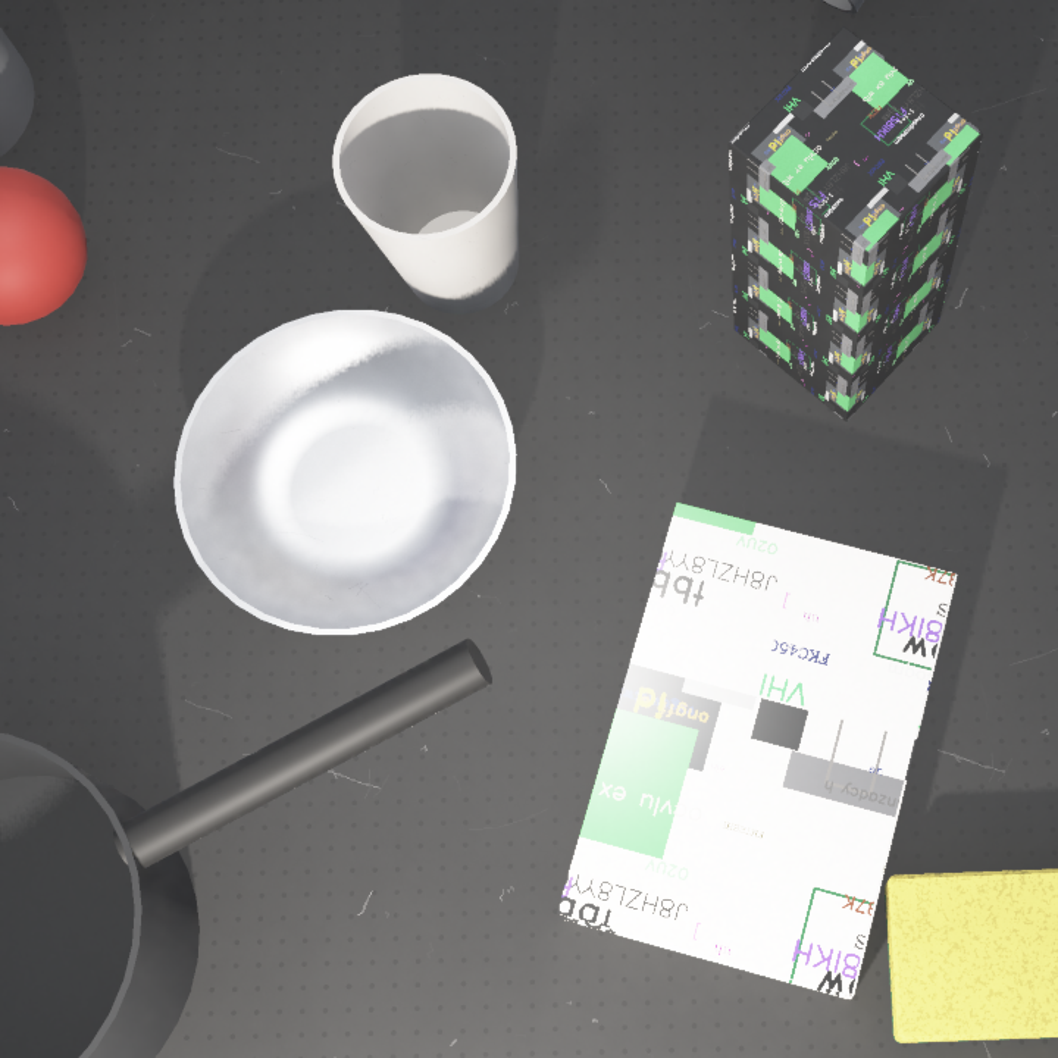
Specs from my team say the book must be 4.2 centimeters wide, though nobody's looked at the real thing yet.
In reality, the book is 13.6 centimeters wide.
